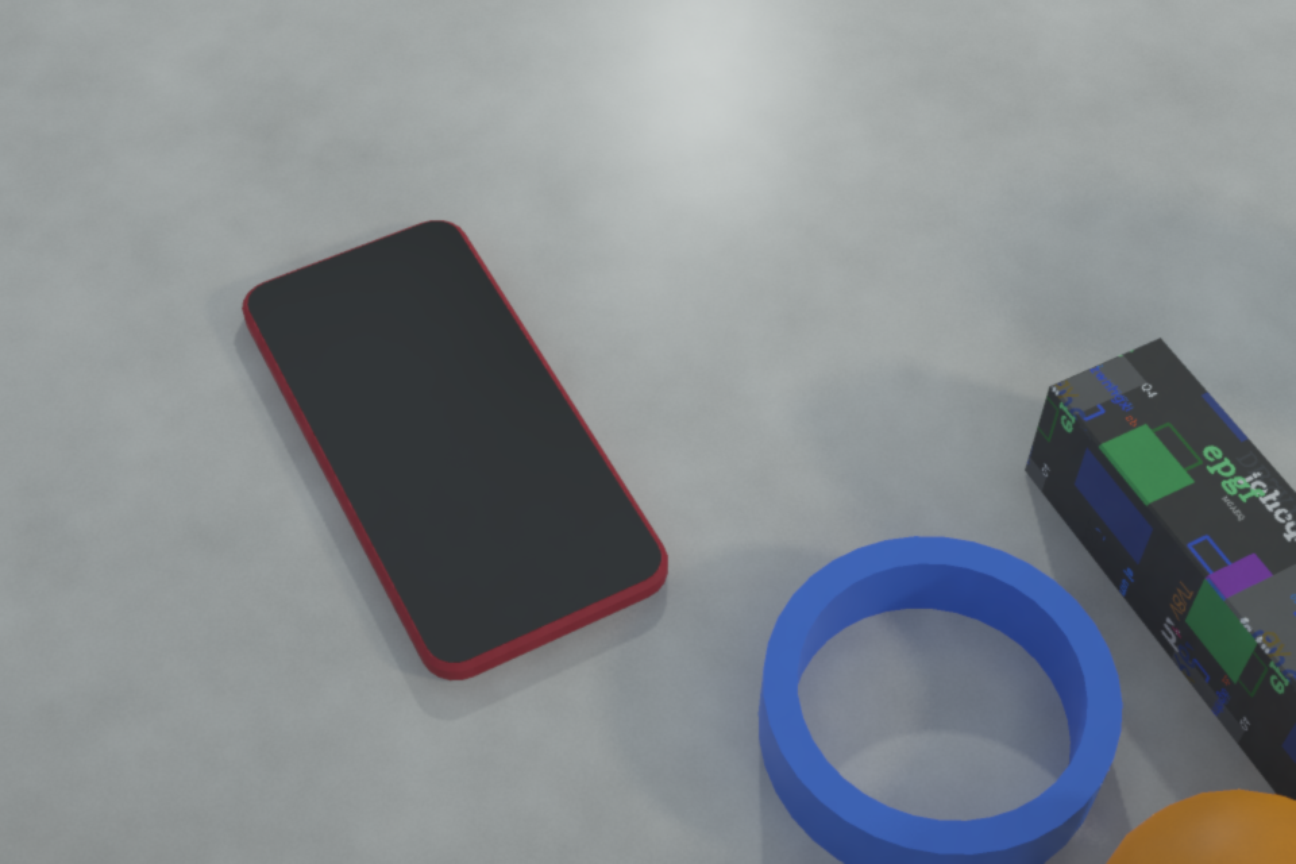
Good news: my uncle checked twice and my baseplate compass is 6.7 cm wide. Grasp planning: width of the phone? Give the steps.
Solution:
Distance from the camera ≈ 55.7 cm
Edges: (338, 501), (560, 385)
Apparent size = √((560 - 338)² + (501 - 385)²) = 250 px
Focal length ≈ 1870 px
Physical size = distance from the camera · apparent size / focal length = 55.7 · 250 / 1870 = 7.4 cm
